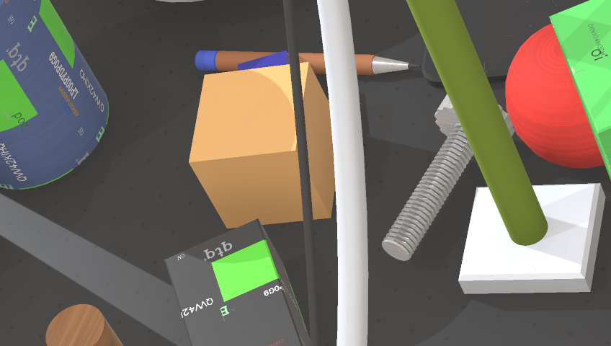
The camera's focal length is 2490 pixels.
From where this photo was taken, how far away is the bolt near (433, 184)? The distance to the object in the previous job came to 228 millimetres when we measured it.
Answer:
Close to 1202 millimetres.
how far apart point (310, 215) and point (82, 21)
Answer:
Approximately 499 millimetres.
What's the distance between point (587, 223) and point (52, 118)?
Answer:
The distance is about 292 millimetres.
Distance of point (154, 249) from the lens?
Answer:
Estimated at 1270 millimetres.
